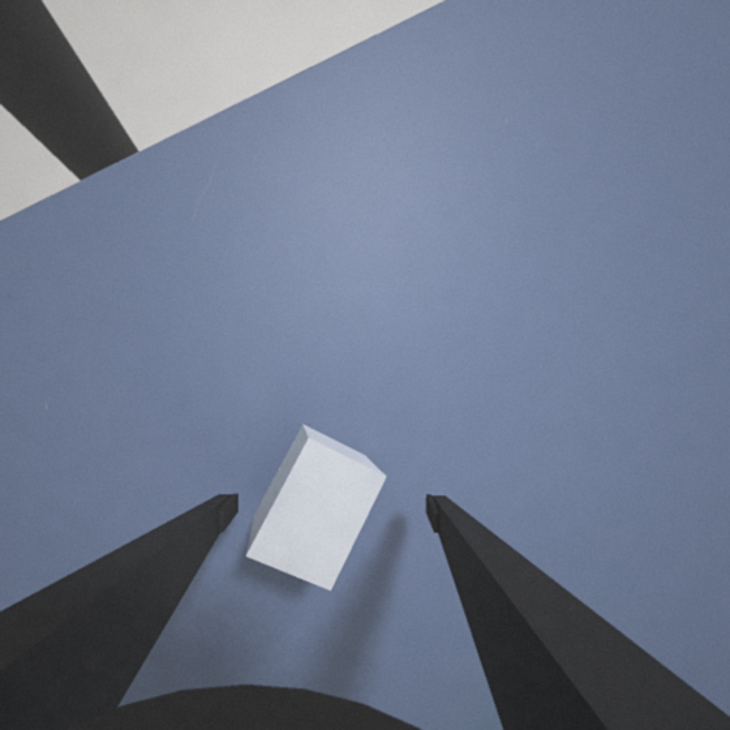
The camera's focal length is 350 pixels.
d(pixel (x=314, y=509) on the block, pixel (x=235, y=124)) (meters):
0.16
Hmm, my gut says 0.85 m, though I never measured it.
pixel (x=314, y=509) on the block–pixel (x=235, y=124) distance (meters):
0.16
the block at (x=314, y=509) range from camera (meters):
0.12
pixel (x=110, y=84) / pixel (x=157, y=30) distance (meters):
0.16
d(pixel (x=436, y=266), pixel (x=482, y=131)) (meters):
0.08
